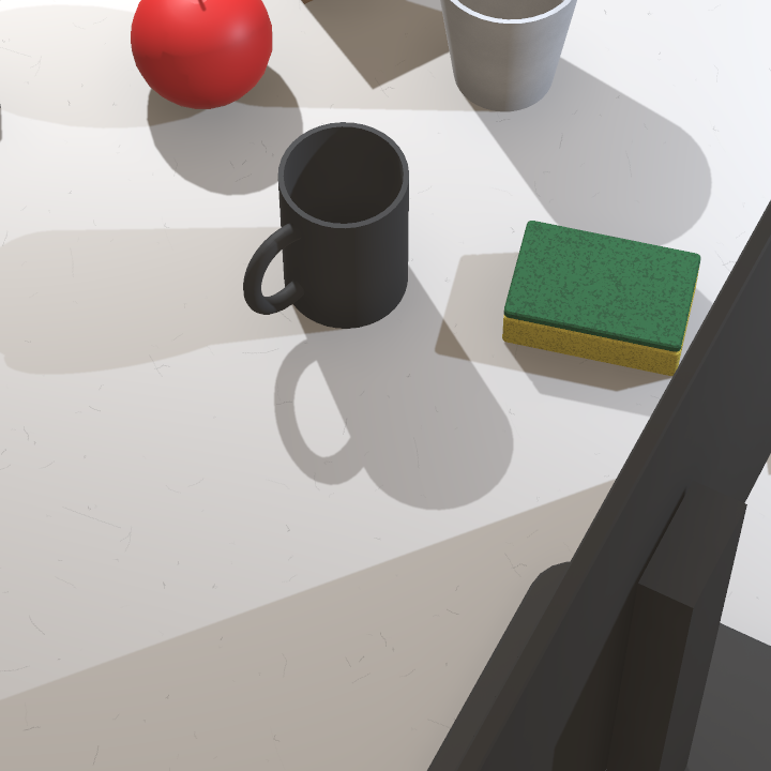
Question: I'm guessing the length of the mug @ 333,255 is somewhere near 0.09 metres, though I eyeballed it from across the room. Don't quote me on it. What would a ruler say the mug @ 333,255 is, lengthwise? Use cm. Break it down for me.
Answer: Distance ≈ 147.9 cm
Edge pixels: (318, 322), (354, 123)
Apparent span = √((354 - 318)² + (322 - 123)²) = 202 px
Focal length ≈ 2690 px
Physical span = distance × apparent span / focal length = 147.9 × 202 / 2690 = 11.1 cm
